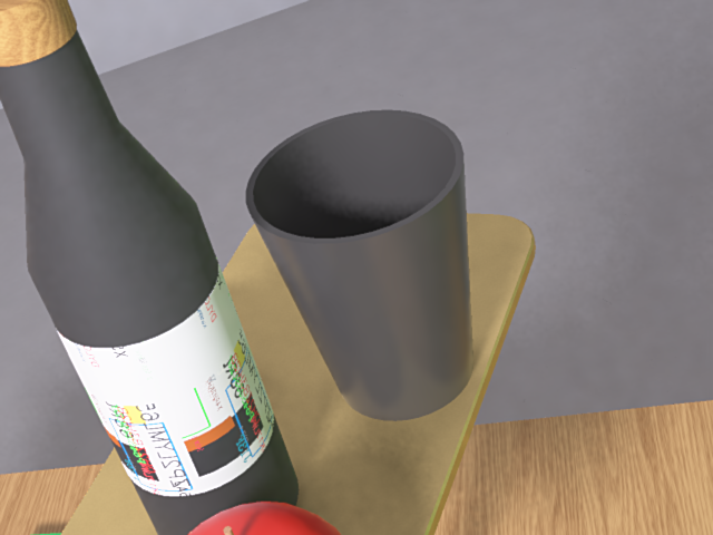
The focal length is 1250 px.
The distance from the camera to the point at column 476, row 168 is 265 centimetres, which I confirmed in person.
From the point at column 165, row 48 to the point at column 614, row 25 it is 119.2 centimetres.
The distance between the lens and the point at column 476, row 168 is 265 centimetres.
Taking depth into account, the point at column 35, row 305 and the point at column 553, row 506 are 186.1 centimetres apart.
